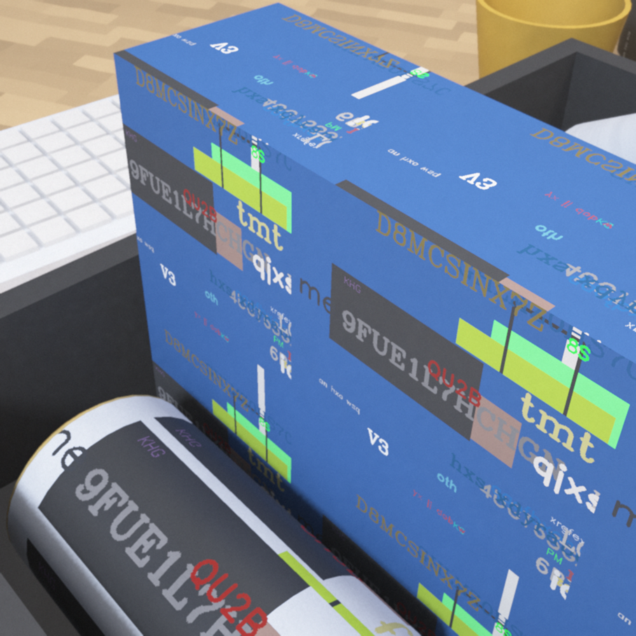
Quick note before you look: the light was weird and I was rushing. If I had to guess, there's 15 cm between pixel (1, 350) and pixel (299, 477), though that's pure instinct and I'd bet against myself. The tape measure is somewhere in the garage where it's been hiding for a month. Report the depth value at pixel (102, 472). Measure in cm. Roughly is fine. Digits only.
26

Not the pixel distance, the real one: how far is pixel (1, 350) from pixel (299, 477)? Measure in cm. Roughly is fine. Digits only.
11

